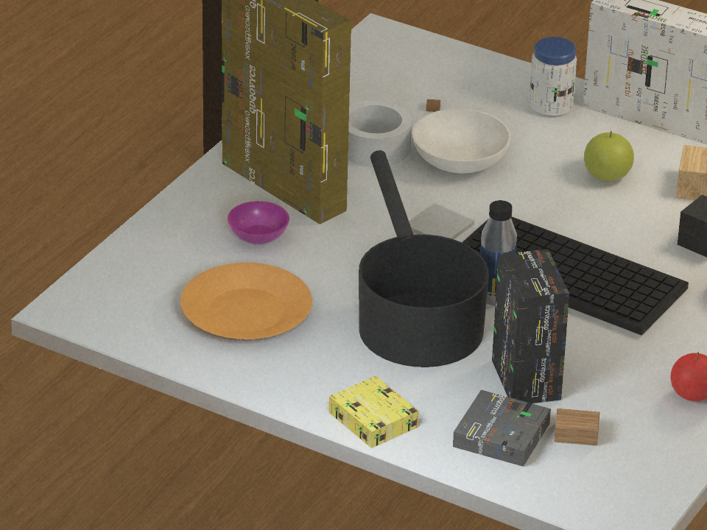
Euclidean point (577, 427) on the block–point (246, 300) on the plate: 0.51 metres
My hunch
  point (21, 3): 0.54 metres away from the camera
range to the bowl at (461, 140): 4.33 metres
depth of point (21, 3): 6.4 metres
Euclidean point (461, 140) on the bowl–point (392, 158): 0.12 metres
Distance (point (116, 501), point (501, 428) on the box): 1.43 metres
